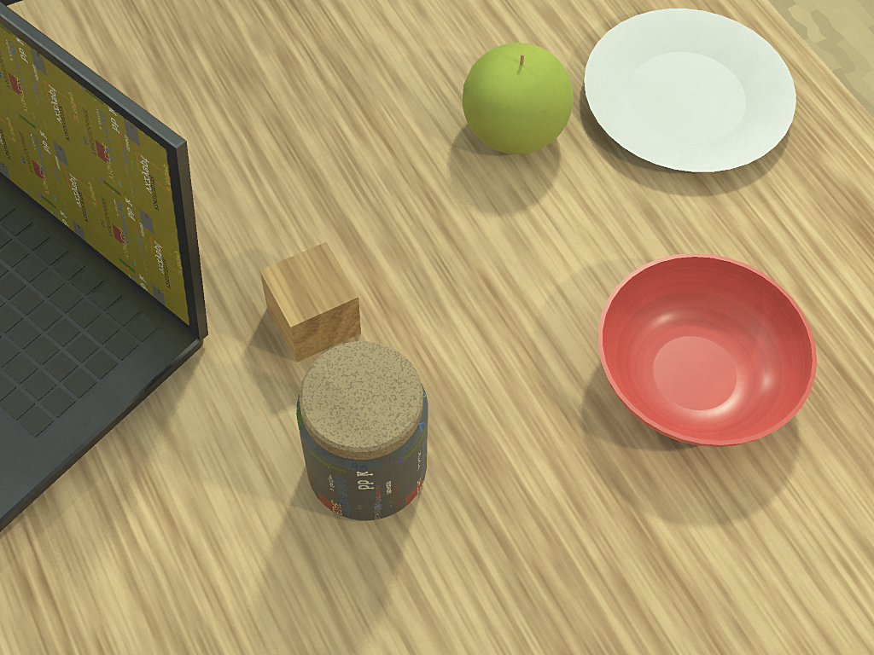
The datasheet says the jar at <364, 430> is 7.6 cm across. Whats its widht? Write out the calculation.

Physical span = 7.6 cm (given)
There's nothing to calculate: the width is 7.6 cm.
